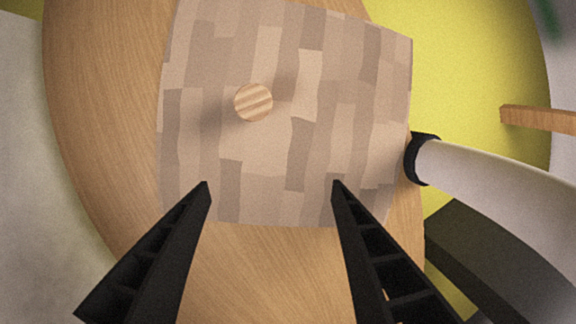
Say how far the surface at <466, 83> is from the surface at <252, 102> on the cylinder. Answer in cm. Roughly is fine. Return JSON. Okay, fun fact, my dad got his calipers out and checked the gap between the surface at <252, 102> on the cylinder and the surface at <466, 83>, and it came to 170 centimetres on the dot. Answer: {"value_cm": 170}
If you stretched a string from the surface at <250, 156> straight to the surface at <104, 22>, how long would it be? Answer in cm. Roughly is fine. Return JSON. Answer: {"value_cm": 38}
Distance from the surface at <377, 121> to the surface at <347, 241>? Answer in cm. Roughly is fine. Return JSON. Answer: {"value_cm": 27}
